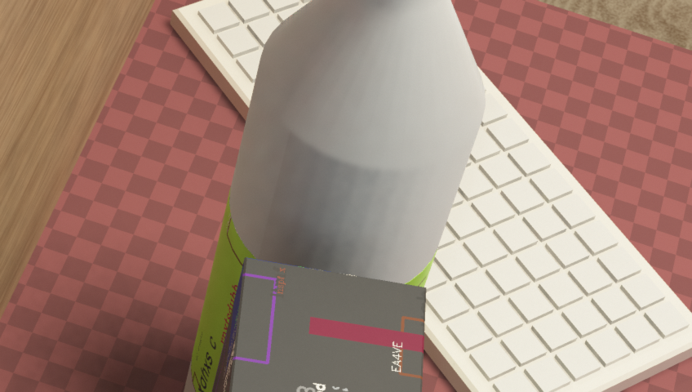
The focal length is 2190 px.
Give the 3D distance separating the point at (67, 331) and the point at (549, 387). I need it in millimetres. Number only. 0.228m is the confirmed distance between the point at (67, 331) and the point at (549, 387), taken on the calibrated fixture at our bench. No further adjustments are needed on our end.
228

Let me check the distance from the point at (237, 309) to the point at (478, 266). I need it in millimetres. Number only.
291

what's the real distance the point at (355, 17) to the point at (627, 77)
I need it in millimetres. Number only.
439

